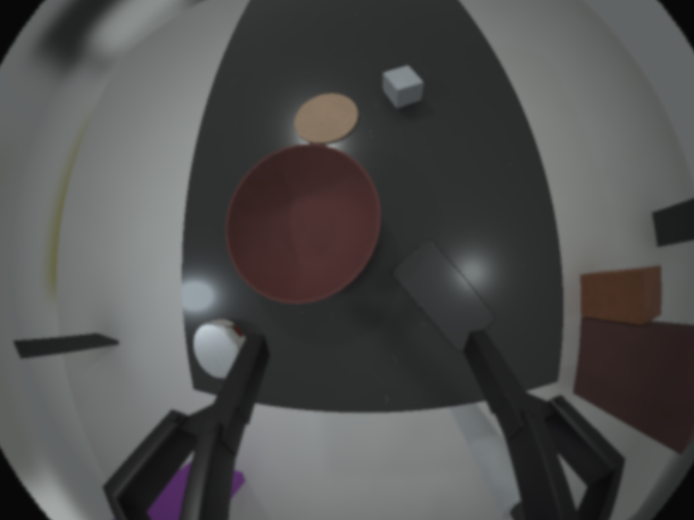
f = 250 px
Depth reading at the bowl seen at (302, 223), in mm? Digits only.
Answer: 328
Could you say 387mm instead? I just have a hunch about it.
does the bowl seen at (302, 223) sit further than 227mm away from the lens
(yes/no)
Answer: yes
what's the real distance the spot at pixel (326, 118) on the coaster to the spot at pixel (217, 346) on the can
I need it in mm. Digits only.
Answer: 370
